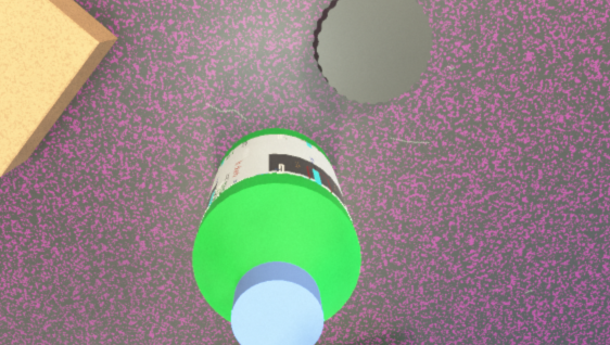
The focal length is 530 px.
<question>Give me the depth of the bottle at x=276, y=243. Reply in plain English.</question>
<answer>Roughly 18.5 cm.</answer>
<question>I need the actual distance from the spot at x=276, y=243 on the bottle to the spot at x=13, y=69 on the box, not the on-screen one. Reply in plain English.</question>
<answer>I get 15.4 cm.</answer>
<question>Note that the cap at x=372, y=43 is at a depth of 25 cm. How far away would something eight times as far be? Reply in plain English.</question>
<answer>That would be 200 cm.</answer>
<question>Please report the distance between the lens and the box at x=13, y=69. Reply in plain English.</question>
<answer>The depth is 23.9 cm.</answer>
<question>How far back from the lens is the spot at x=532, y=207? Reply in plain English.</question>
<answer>31 cm.</answer>
